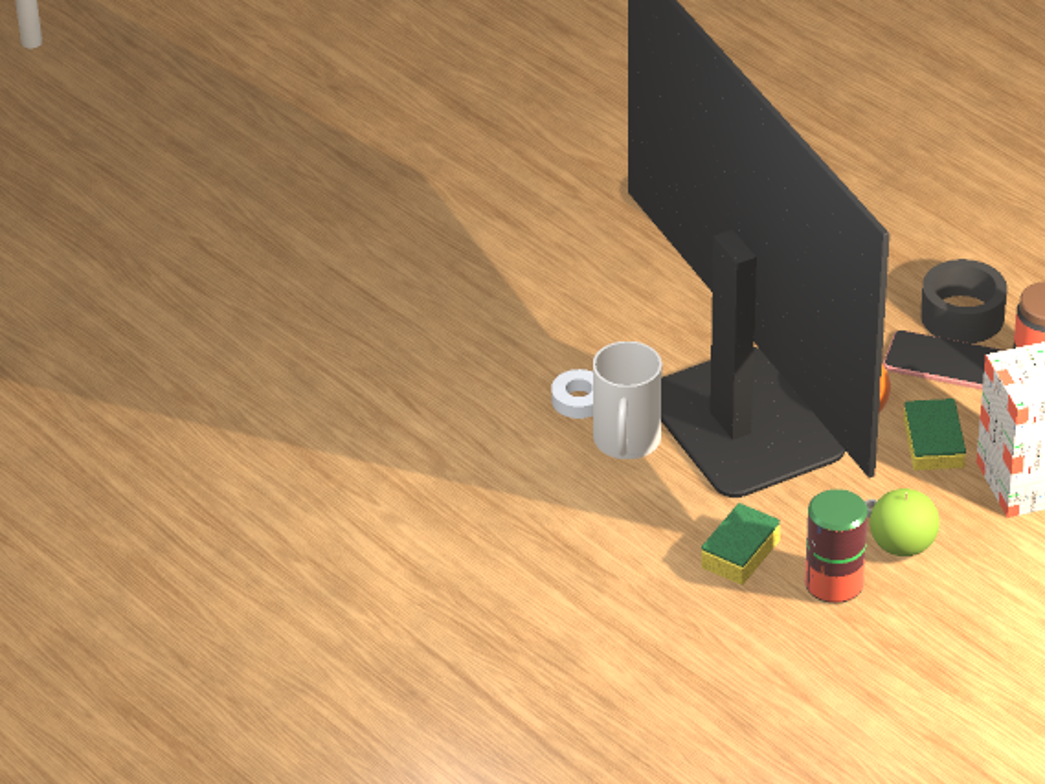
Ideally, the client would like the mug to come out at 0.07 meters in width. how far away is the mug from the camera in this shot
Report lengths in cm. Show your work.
Physical span ≈ 7.6 cm
Opposite edges: (594, 400), (660, 400)
Span in the image = 660 - 594 = 66 px
Focal length ≈ 3730 px
Distance = focal length × physical span / span in the image = 3730 × 7.6 / 66 = 429.5 cm
